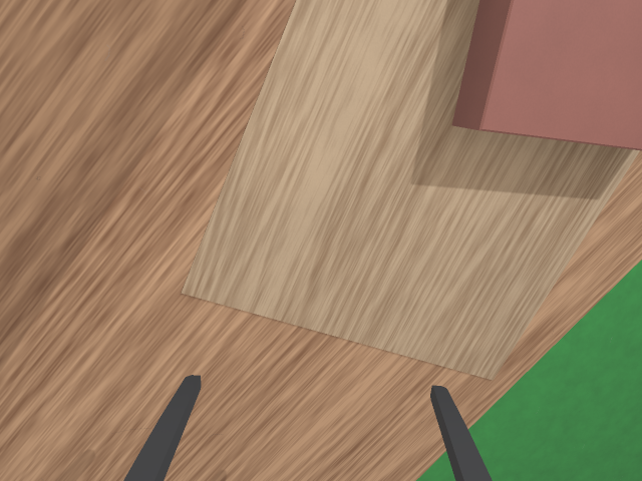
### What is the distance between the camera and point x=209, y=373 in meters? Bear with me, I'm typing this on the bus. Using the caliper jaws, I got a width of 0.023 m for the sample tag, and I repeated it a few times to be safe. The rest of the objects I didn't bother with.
It's about 0.216 m away.

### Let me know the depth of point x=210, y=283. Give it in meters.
About 0.198 m.

